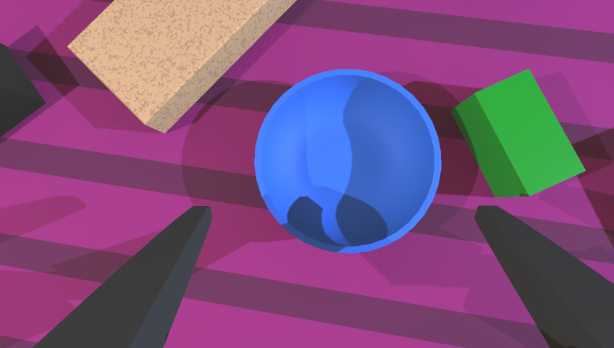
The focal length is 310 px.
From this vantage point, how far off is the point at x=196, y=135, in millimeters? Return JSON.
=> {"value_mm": 174}
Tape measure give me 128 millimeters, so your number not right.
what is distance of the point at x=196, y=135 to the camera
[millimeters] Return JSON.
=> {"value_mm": 128}
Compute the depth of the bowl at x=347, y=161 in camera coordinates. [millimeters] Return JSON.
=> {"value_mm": 121}
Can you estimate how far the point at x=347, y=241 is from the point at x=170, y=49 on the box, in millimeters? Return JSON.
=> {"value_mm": 96}
